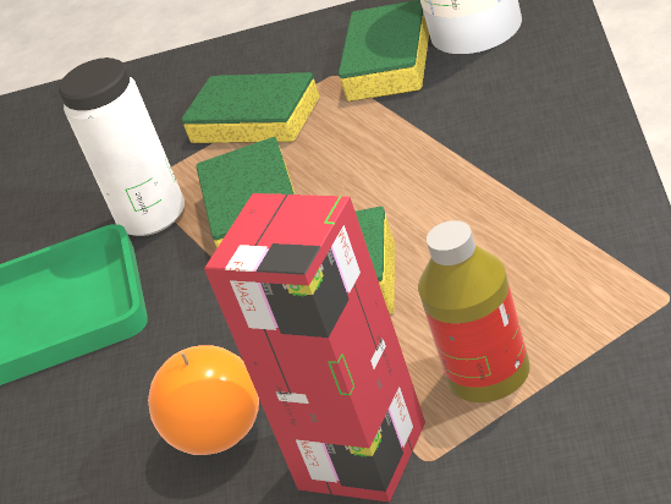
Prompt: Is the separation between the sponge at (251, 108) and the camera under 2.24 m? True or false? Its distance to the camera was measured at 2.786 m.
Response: False.

